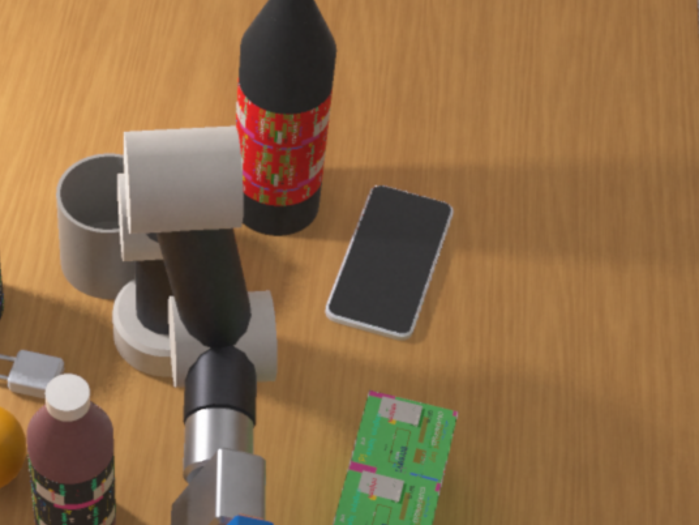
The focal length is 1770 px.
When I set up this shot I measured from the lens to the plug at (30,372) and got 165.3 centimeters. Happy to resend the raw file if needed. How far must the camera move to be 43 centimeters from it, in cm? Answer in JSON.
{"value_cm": 122.3}
